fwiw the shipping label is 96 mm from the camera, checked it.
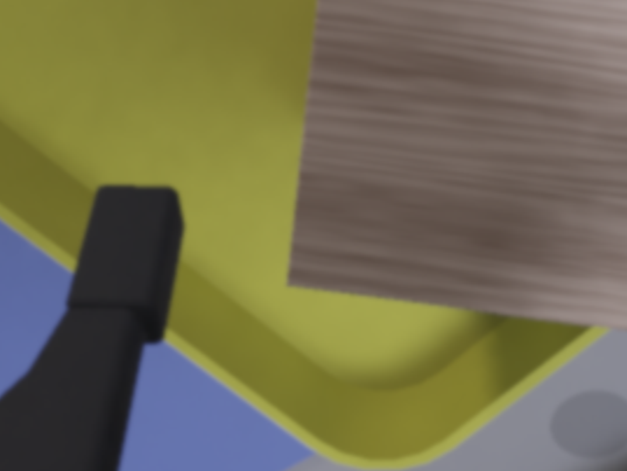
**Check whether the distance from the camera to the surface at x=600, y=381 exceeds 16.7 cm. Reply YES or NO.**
YES

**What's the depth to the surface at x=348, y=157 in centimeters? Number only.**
13.9

